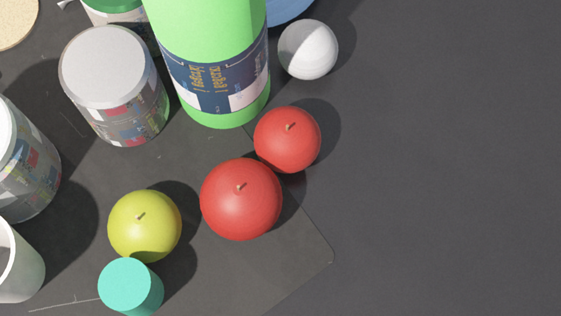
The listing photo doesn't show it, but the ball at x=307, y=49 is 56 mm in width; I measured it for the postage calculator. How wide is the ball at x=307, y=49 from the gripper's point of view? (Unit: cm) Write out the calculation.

True span = 5.6 cm (as stated)
So the width is 5.6 cm.
